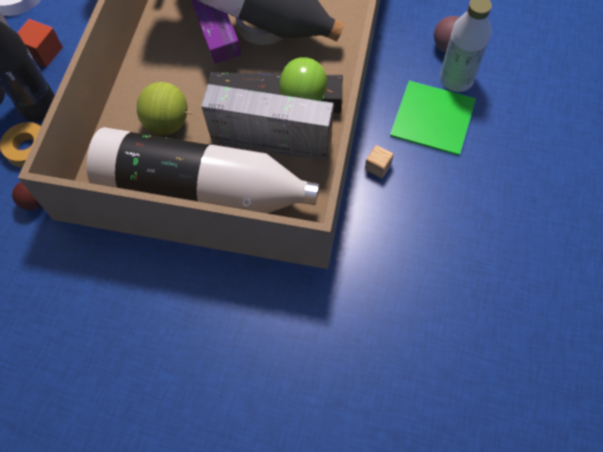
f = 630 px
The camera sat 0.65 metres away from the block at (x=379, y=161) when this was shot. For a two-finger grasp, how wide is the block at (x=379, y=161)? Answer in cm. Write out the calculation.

Depth ≈ 65.0 cm, as given
Edges: (368, 156), (388, 166)
Span in pixels = √((388 − 368)² + (166 − 156)²) = 22 px
Actual span = depth × span in pixels / focal length = 65.0 × 22 / 630 = 2.3 cm
